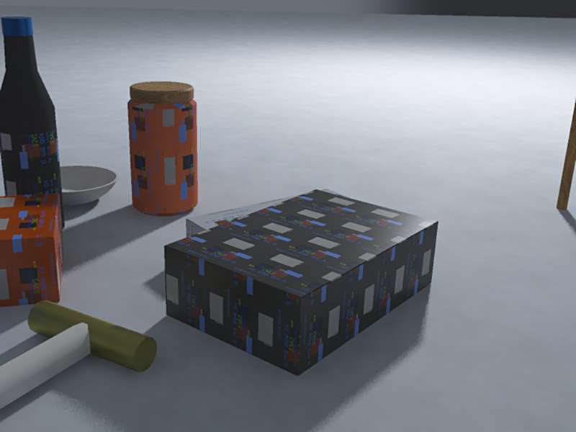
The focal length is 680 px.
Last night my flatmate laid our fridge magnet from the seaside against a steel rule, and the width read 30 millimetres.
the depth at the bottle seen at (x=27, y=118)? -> ~703 millimetres
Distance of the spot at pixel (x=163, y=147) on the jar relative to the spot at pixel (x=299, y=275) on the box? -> ~334 millimetres
